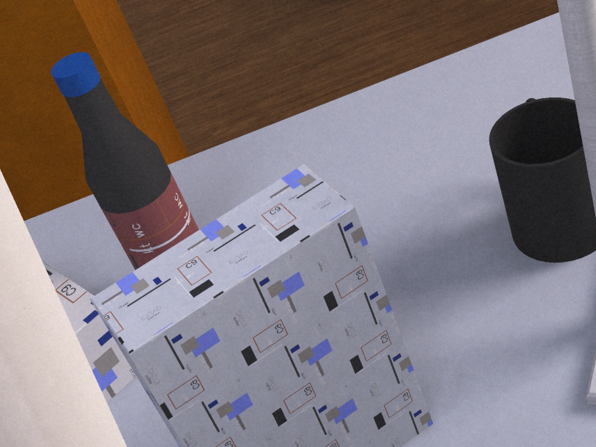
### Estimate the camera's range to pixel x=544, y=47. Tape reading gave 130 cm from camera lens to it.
130 cm.

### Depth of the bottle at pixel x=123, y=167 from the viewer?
Roughly 103.8 cm.

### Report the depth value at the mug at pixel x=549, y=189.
Roughly 99.1 cm.

